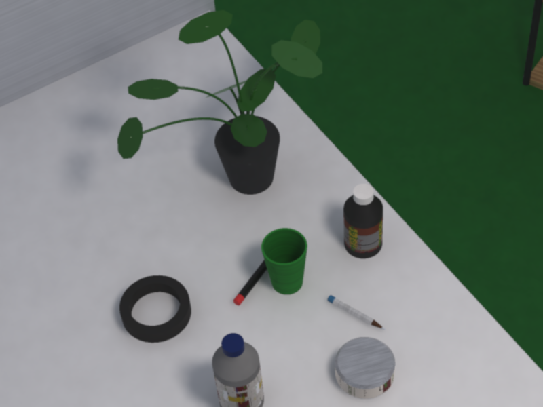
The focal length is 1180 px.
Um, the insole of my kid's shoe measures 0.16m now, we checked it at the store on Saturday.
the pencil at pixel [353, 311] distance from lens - 1.74m
